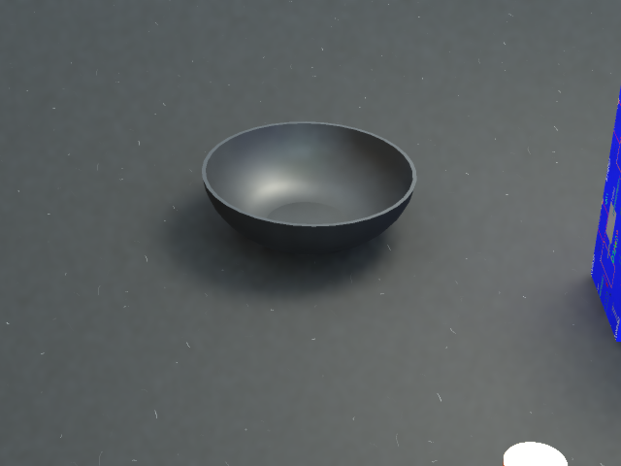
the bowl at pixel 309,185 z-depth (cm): 114
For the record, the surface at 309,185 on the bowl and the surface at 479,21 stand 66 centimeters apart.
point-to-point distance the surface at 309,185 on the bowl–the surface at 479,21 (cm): 66
